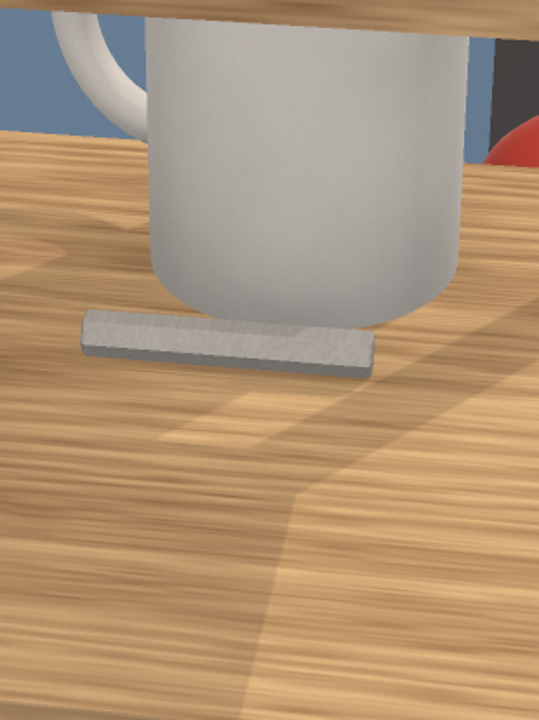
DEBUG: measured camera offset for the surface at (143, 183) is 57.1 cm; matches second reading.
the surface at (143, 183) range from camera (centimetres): 57.1
